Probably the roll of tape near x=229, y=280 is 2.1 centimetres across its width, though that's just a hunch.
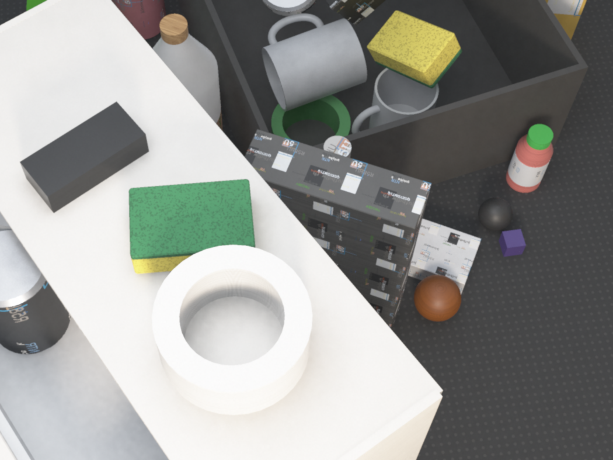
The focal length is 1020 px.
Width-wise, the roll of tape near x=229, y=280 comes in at 11.3 centimetres.
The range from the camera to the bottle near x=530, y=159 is 127.9 centimetres.
